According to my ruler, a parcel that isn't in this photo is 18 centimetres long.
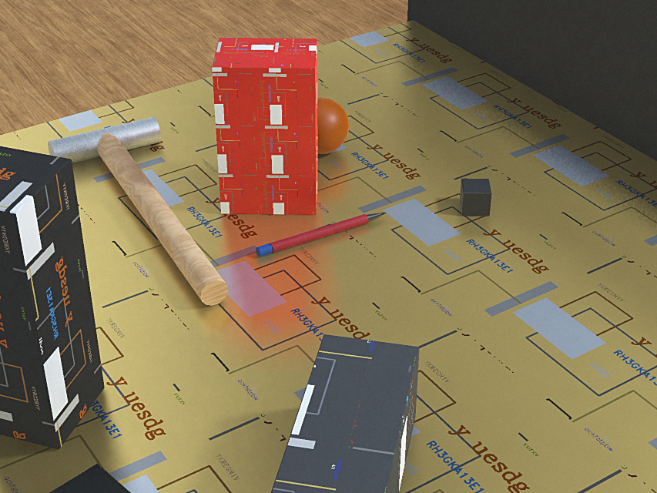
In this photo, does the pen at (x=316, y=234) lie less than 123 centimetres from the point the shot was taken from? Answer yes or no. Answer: yes
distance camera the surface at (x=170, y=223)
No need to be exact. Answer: 104 centimetres
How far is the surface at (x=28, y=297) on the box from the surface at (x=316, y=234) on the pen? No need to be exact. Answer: 35 centimetres
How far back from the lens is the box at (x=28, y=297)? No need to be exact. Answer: 77 centimetres
